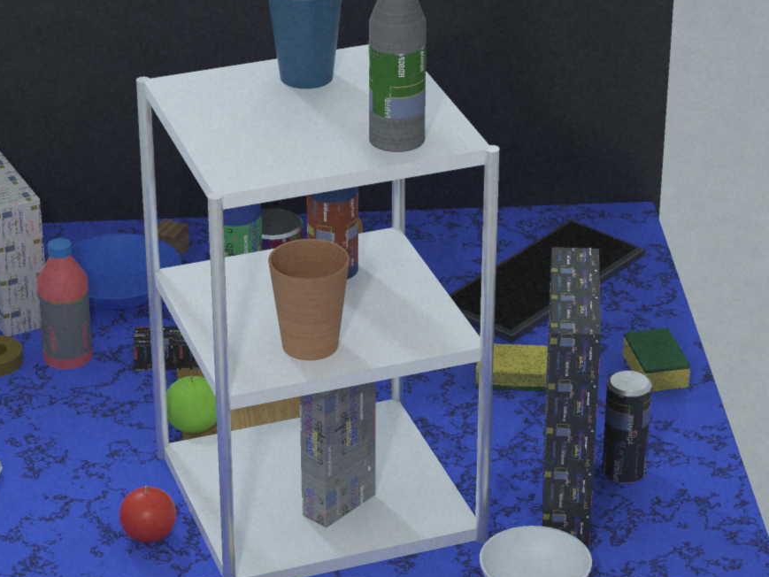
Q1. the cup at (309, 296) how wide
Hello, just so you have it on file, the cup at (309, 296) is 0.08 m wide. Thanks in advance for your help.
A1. 0.08 m

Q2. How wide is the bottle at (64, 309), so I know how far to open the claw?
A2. 0.07 m

